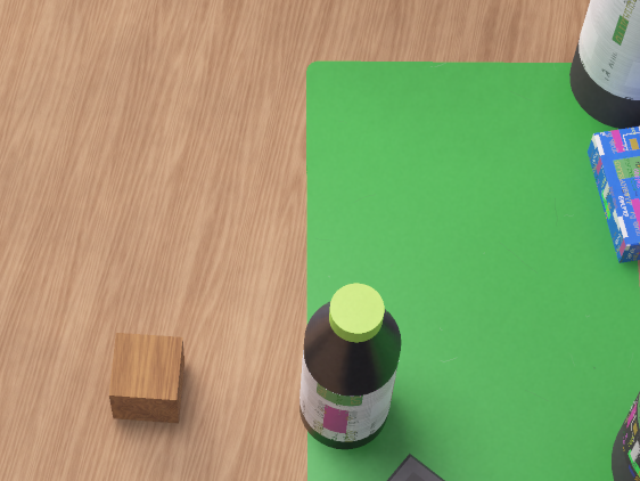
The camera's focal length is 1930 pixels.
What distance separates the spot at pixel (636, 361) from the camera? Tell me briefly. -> 123 cm or so.
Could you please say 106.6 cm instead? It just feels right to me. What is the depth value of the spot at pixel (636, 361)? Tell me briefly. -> Looks like 123 cm.
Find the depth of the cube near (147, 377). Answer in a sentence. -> It's 117 cm away.
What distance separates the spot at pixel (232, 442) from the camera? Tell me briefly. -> Approximately 119.8 cm.
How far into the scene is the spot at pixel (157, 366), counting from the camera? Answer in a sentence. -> Its depth is about 117.3 cm.
